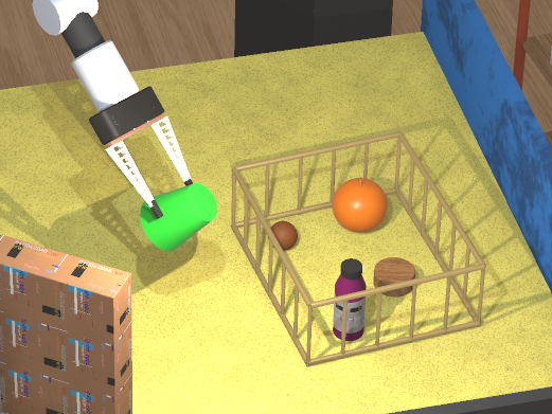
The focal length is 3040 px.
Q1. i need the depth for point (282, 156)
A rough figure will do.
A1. approximately 4.4 m

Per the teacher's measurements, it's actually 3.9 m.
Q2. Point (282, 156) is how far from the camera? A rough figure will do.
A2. 3.9 m

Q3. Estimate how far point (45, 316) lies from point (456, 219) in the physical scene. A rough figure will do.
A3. approximately 0.6 m

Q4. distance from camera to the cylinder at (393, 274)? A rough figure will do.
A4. approximately 3.8 m

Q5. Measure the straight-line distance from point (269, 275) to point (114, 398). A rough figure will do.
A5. approximately 0.3 m

